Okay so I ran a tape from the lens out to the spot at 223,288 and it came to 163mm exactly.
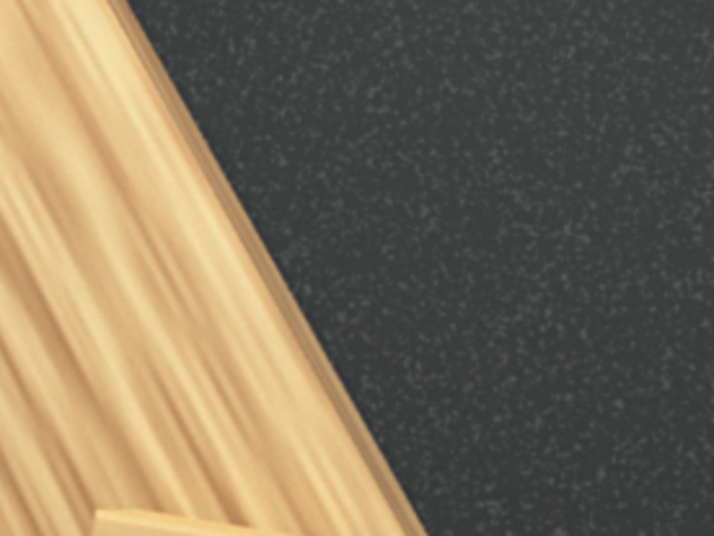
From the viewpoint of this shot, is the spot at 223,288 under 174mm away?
yes
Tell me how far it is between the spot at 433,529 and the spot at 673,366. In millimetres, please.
188mm
